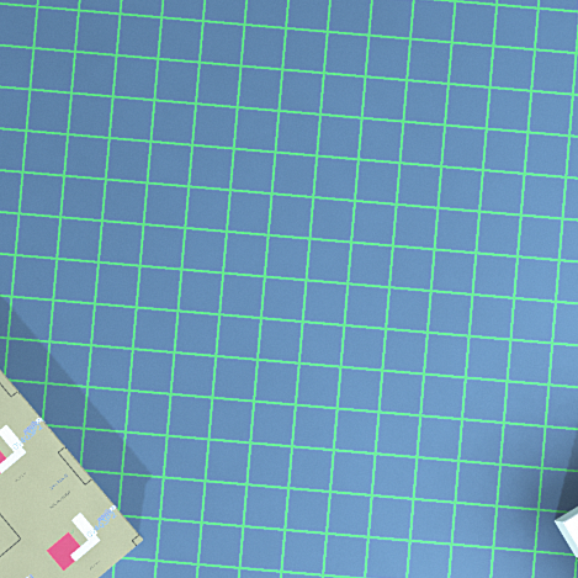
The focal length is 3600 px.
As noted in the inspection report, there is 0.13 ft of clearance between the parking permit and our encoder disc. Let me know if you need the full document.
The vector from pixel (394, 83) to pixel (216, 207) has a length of 0.3 ft.
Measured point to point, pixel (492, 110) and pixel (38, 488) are 0.9 ft apart.
